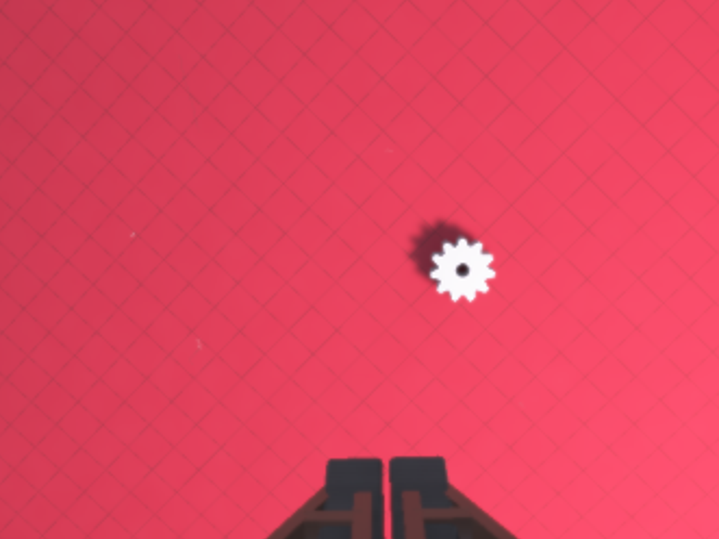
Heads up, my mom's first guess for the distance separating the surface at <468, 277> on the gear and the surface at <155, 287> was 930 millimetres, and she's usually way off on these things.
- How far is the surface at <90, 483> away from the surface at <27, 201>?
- 158 millimetres
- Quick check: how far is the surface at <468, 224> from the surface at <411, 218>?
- 29 millimetres
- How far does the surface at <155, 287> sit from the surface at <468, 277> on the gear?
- 164 millimetres
